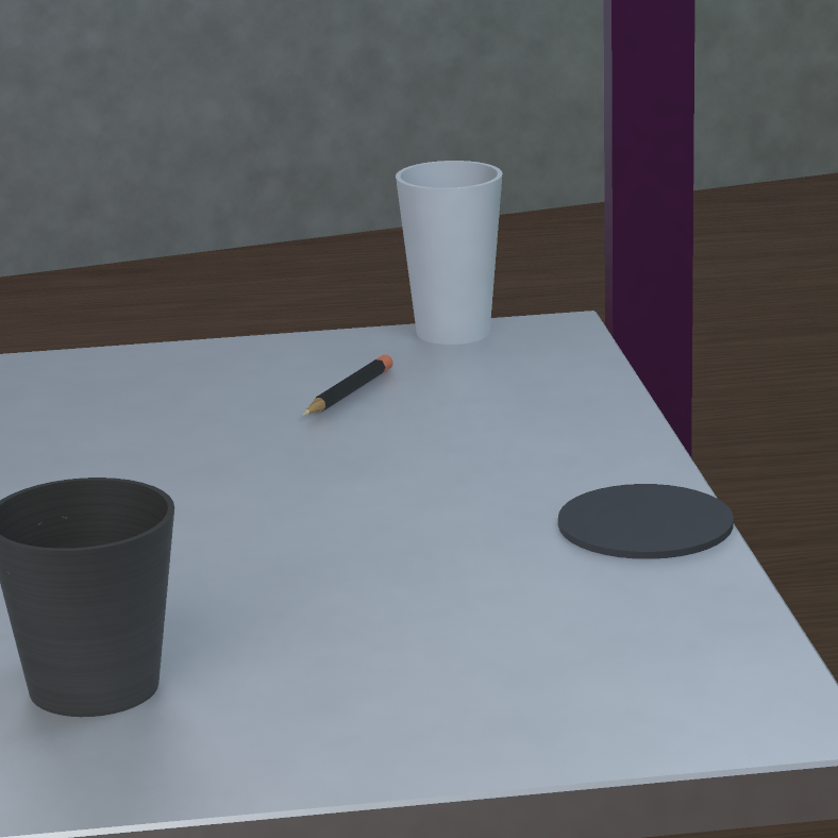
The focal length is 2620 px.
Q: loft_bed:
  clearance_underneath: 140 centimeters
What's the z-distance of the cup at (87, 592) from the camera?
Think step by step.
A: True span ≈ 11.3 cm
Edge pixels: (79, 479), (79, 716)
Apparent span = 716 - 479 = 237 px
Depth = focal length × true span / apparent span = 2620 × 11.3 / 237 = 124.9 cm
